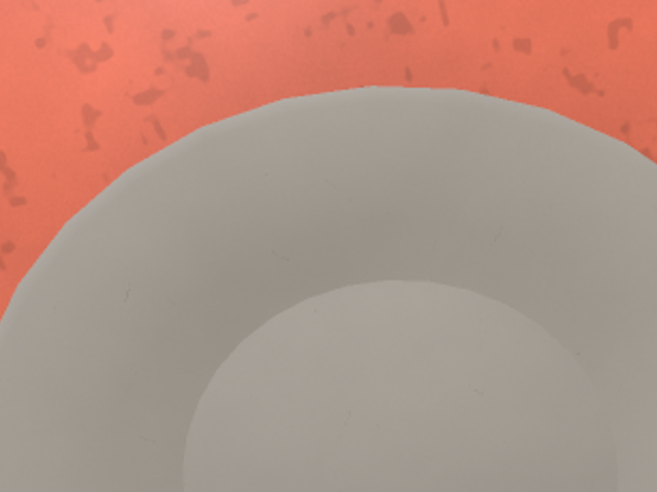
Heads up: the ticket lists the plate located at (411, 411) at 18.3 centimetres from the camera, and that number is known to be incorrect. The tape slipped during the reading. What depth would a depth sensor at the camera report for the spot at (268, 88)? About 15.4 centimetres.
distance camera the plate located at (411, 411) About 15.8 centimetres.
